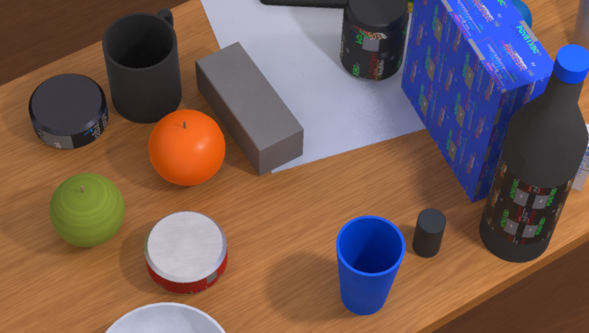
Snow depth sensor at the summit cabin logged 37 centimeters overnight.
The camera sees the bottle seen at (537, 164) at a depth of 113 centimeters.
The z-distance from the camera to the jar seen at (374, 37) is 134 centimeters.
